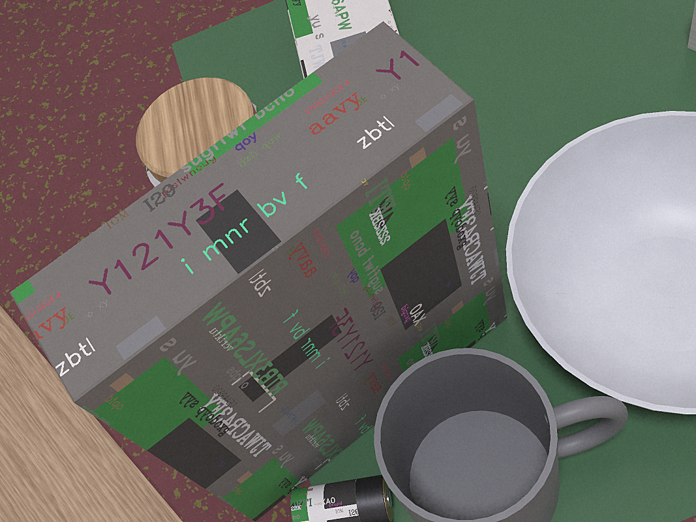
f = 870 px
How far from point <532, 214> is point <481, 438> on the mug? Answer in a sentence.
The distance is about 12.8cm.
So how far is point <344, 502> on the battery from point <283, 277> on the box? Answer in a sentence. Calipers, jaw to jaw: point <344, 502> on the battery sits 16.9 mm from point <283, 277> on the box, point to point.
About 16.9cm, going by the photo. Is 16.9 mm a typo?
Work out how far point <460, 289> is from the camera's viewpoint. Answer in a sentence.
I'd say 44.1cm.
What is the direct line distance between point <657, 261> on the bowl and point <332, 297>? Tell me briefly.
Somewhere around 22.8cm.
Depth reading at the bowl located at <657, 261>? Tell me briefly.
Somewhere near 50cm.
